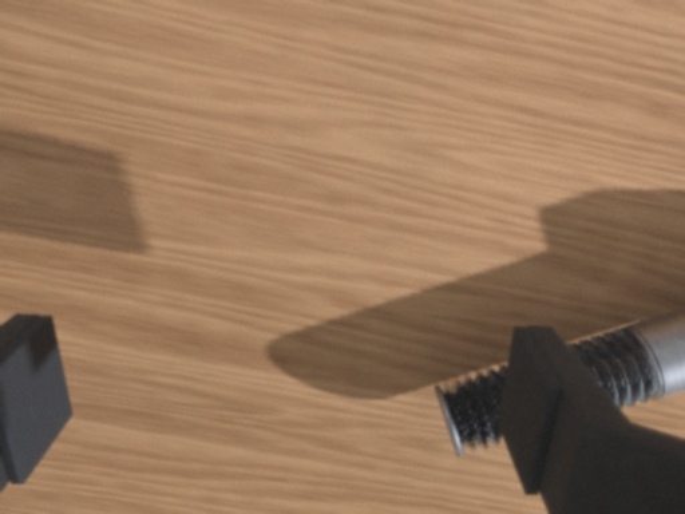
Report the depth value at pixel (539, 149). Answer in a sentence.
The distance from the camera to pixel (539, 149) is 13.9 cm.

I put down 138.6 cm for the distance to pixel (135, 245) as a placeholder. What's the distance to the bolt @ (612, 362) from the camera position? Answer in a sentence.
The range from the camera to the bolt @ (612, 362) is 13.5 cm.

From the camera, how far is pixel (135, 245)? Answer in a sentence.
In camera coordinates, pixel (135, 245) has a depth of 14.3 cm.

